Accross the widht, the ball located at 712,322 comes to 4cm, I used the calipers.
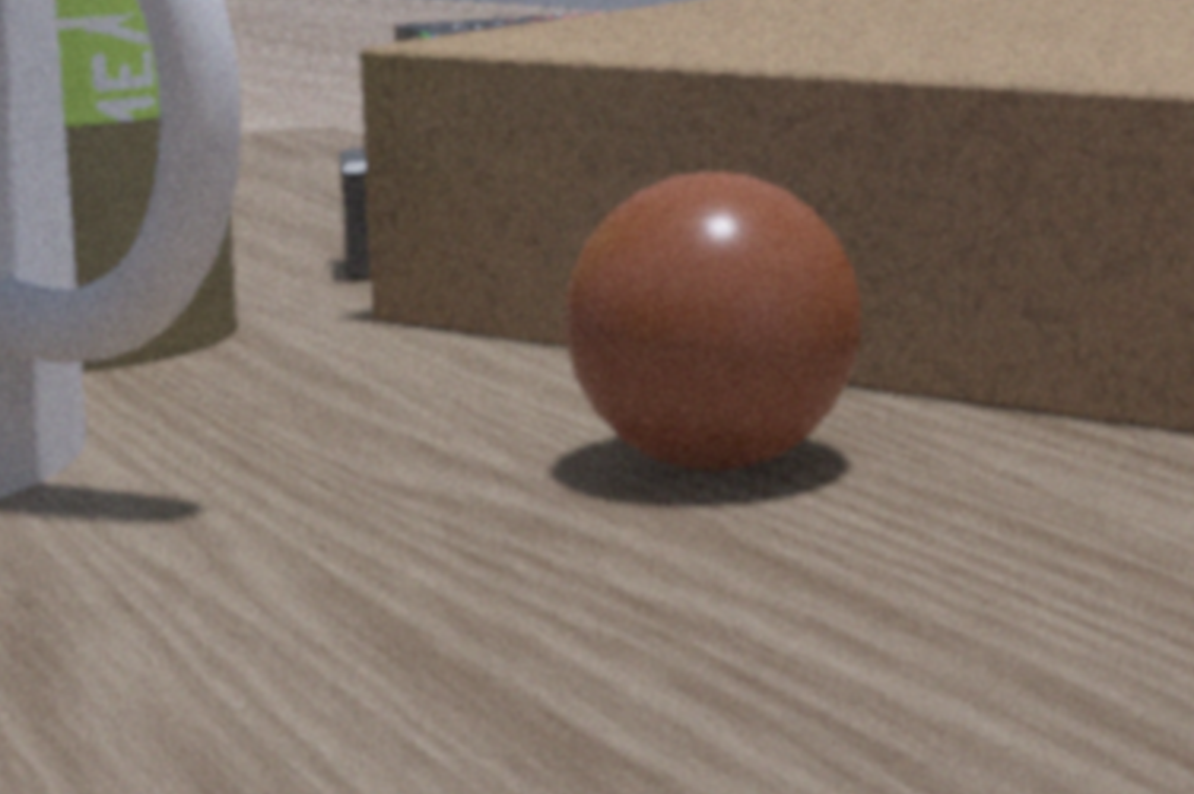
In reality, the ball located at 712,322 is 4cm wide.
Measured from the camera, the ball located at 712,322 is 33cm away.
